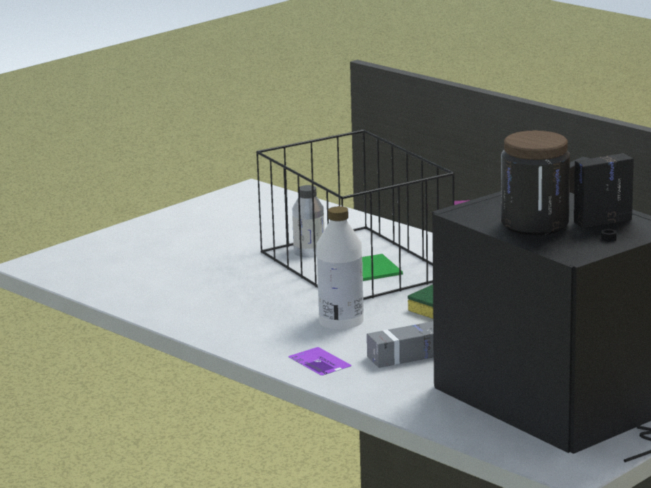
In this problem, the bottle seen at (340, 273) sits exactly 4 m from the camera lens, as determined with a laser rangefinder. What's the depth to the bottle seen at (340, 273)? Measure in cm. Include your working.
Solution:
Depth: about 400.0 cm, as given
No estimate is needed, so the answer is 400.0 cm.
